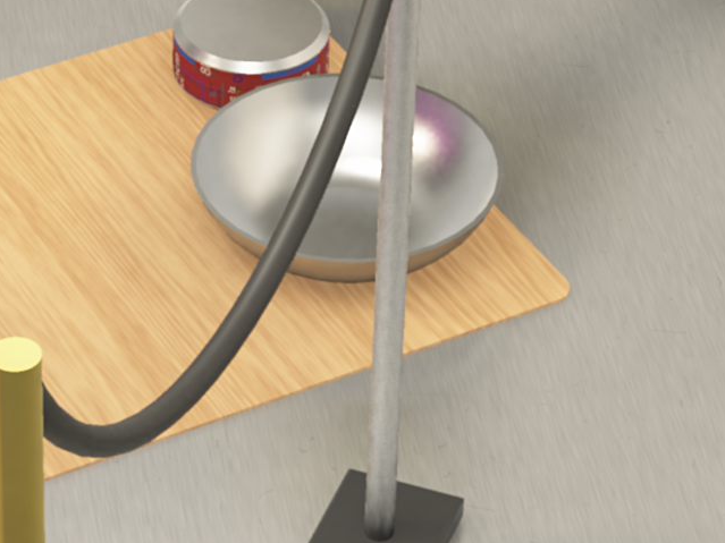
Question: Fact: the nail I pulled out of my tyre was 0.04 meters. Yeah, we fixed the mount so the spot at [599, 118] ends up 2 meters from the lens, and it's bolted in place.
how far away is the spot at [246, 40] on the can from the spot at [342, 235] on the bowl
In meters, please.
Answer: About 0.13 meters.

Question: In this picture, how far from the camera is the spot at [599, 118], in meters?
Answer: 2 meters.

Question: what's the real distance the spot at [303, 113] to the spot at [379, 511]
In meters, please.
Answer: About 0.28 meters.

